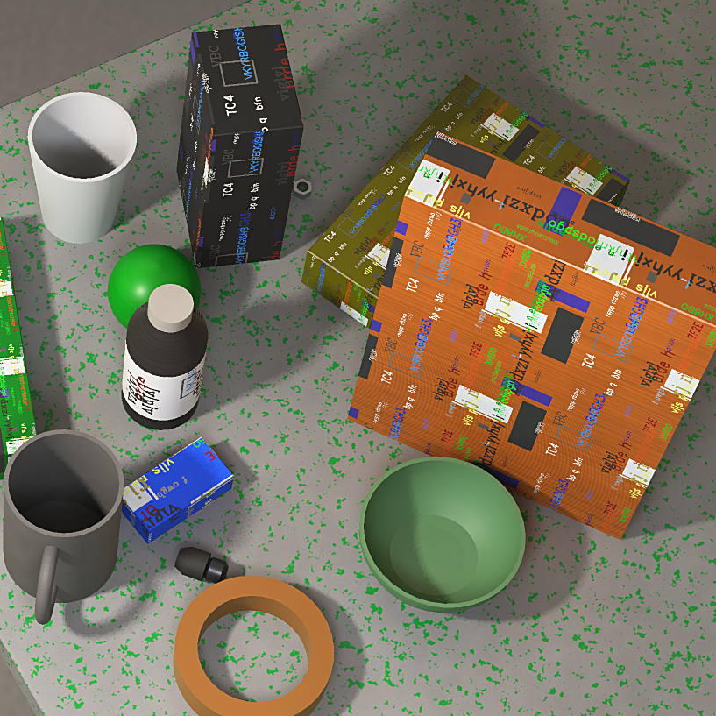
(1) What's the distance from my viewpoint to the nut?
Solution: 1.88 meters.
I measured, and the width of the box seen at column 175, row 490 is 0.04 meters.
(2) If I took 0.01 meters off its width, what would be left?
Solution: 0.03 meters.
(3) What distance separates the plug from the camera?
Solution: 1.66 meters.
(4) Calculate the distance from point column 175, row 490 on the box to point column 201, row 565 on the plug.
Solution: 0.06 meters.
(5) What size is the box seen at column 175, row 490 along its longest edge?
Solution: 0.07 meters.
